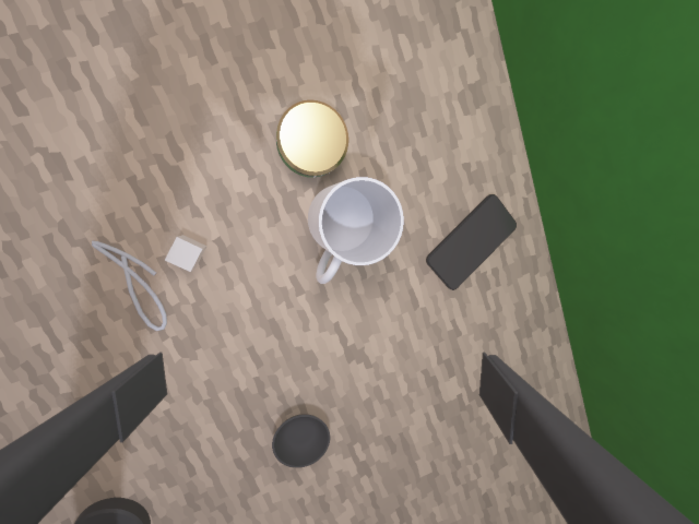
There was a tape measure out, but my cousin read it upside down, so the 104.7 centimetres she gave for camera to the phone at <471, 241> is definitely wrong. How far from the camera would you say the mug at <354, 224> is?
45.4 centimetres
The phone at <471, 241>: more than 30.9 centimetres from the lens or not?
yes
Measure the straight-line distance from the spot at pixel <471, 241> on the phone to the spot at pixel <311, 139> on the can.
26.5 centimetres
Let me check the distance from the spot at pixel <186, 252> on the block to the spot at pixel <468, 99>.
41.5 centimetres
